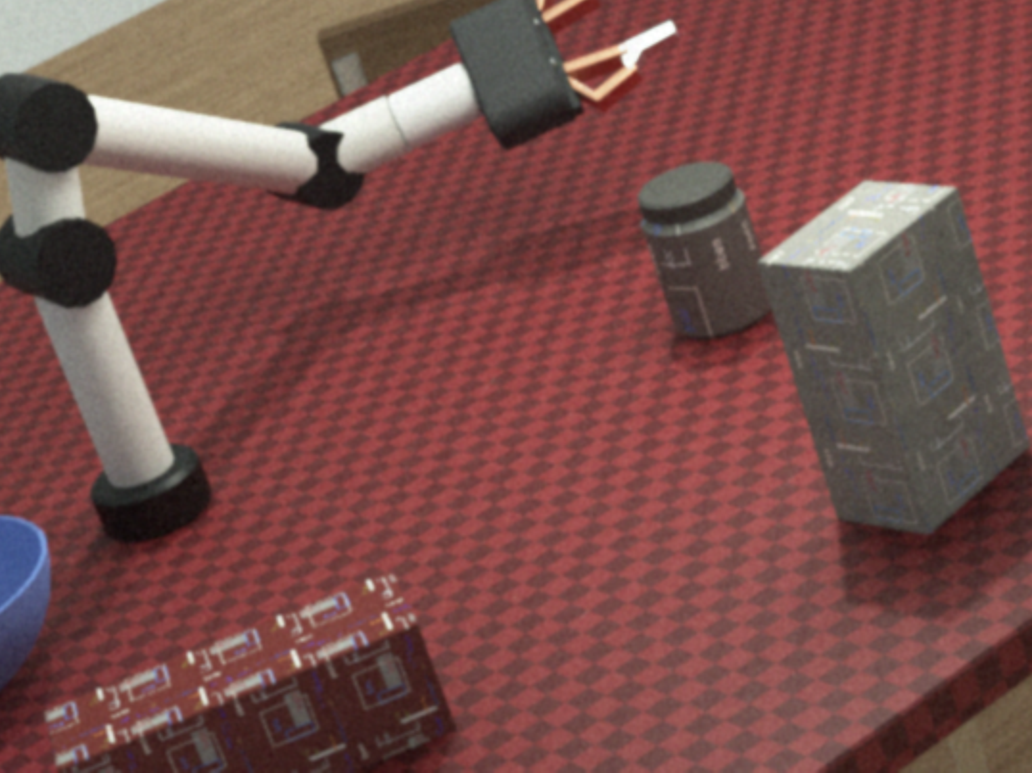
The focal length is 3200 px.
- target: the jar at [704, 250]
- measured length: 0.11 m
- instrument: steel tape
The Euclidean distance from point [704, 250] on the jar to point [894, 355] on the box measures 0.32 m.
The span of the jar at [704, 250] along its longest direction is 0.11 m.
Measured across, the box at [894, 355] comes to 0.11 m.
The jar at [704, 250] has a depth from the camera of 1.96 m.
